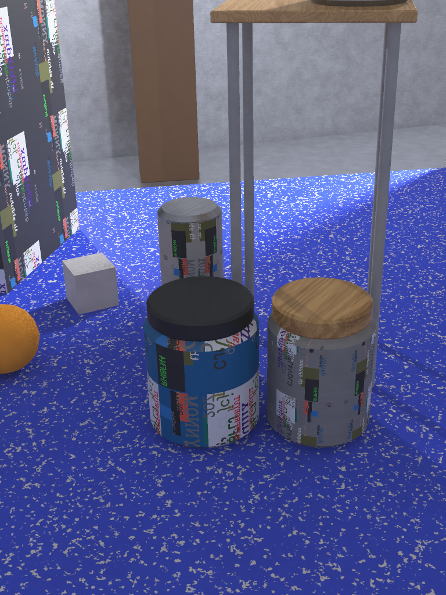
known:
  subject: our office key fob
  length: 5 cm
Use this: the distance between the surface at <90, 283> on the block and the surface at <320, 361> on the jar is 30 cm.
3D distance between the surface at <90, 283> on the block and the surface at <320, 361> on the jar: 30 cm
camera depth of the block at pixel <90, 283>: 75 cm
